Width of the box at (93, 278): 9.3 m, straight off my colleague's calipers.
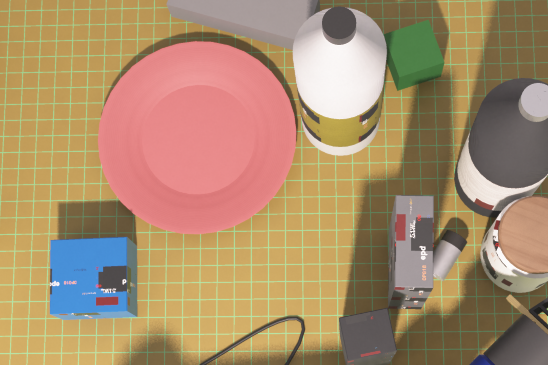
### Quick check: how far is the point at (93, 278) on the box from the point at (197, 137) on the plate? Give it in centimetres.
20.2 cm

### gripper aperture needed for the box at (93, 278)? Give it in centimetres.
I think there's been a mix-up: it looks like 9.3 cm, not 9.3 m.

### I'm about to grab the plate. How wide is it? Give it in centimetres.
22 cm

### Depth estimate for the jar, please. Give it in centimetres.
114.9 cm

